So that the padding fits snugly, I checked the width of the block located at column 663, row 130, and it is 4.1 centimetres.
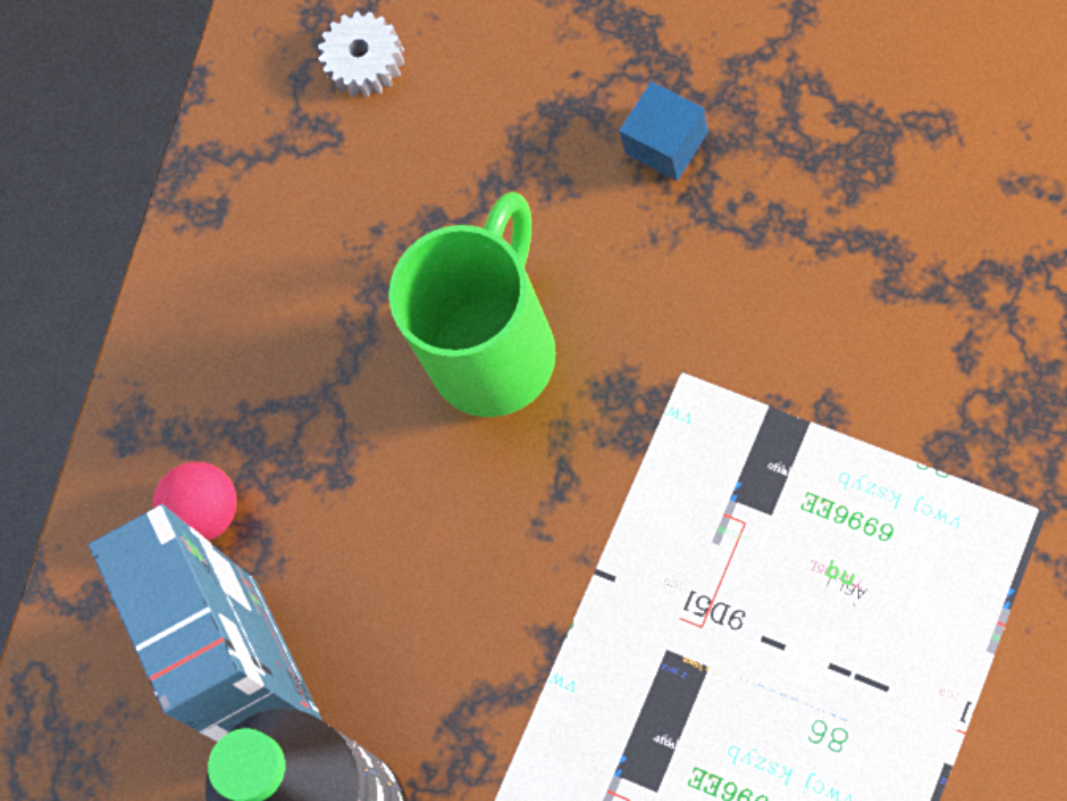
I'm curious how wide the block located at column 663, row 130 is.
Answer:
4.1 centimetres
